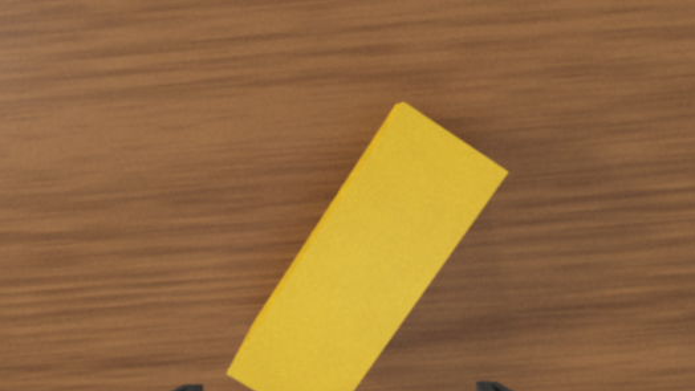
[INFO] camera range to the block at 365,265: 10 in
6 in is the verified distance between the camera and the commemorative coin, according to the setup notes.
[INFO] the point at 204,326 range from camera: 13 in
